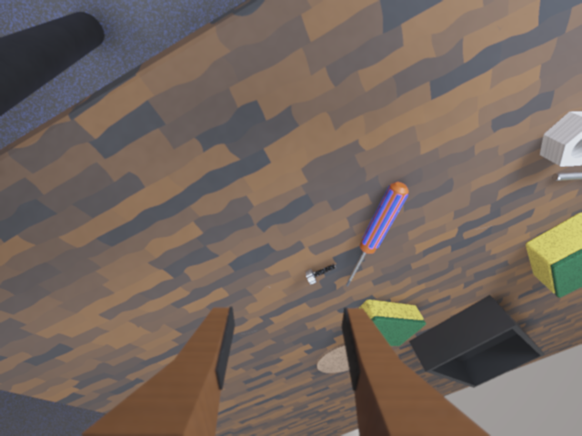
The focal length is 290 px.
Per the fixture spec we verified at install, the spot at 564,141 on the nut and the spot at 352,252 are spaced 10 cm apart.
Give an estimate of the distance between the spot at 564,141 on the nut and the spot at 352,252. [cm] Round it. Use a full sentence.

Measured point to point, the spot at 564,141 on the nut and the spot at 352,252 are 10 cm apart.

